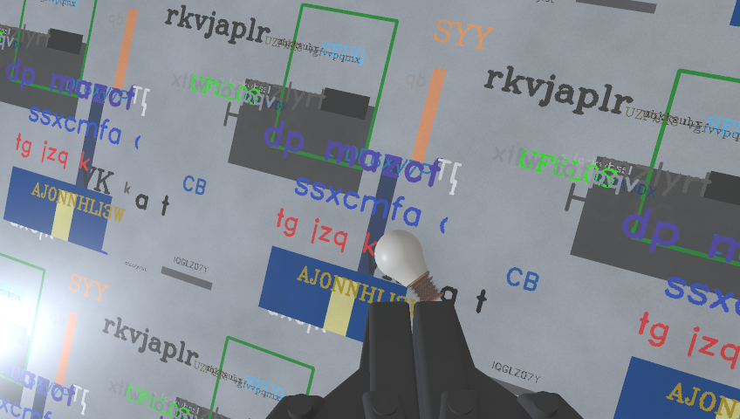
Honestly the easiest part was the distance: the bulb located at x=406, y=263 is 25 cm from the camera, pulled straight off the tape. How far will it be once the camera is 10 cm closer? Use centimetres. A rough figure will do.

15 cm

